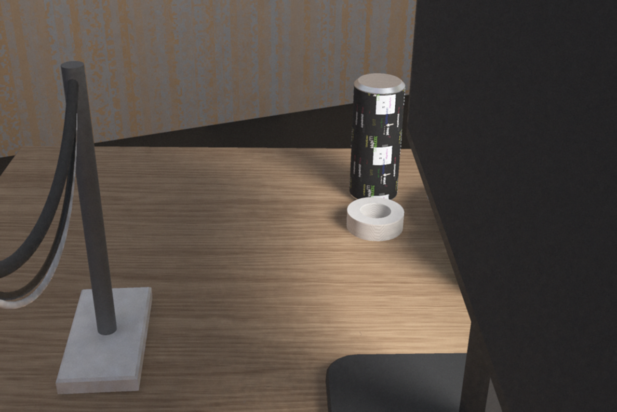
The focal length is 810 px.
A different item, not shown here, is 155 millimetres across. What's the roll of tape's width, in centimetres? Around 5.6 centimeters across.
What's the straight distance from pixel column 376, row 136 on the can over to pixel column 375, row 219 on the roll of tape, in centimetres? Looks like 8.9 centimeters.
